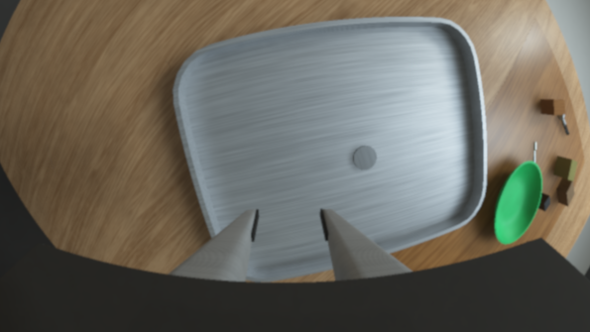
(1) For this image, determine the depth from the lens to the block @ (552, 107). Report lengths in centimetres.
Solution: 20
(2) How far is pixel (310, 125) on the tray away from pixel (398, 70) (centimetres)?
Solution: 10
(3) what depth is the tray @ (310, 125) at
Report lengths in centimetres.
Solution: 21
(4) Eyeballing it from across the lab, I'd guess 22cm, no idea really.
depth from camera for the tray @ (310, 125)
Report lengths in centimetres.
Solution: 21
